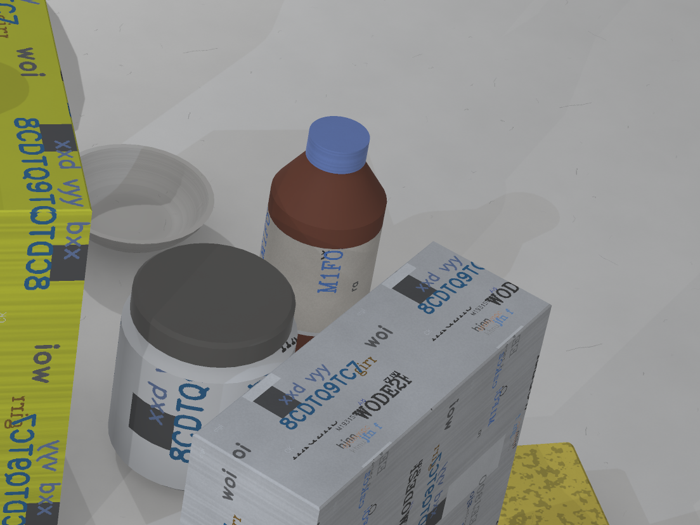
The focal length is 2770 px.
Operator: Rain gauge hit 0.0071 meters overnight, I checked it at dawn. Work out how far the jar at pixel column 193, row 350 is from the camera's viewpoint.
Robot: Approx. 1.25 meters
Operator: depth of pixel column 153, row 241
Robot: Approx. 1.42 meters
